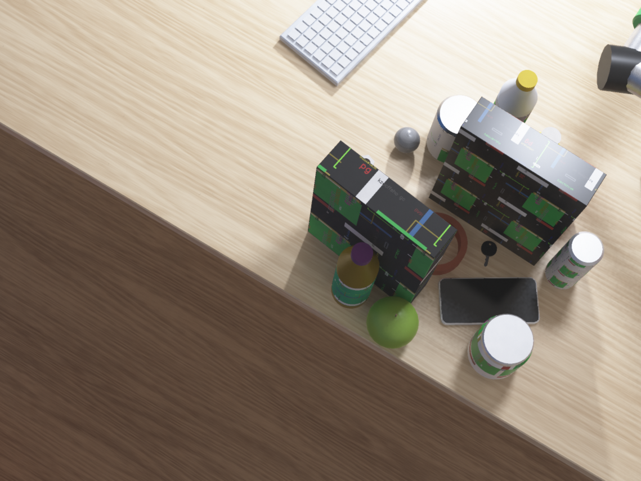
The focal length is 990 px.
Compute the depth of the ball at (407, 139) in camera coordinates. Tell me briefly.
That's 159 cm.

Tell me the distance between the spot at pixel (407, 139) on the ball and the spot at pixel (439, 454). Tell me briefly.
It's about 97 cm.

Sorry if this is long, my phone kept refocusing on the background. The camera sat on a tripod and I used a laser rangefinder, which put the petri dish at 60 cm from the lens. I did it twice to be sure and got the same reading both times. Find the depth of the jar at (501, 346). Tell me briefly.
143 cm, roughly.

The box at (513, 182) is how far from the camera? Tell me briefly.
About 139 cm from the camera.

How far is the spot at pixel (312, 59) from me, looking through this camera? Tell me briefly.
Looks like 166 cm.

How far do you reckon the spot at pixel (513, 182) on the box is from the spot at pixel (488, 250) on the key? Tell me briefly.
It's about 21 cm.

